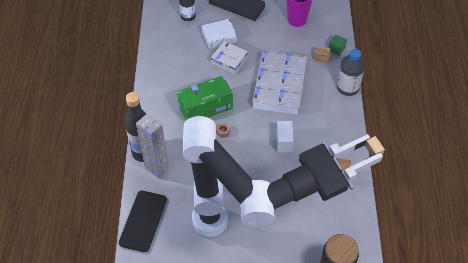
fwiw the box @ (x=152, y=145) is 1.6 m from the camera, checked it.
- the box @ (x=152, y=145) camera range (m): 1.6
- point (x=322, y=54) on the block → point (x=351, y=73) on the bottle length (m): 0.15
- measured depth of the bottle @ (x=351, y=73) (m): 1.79
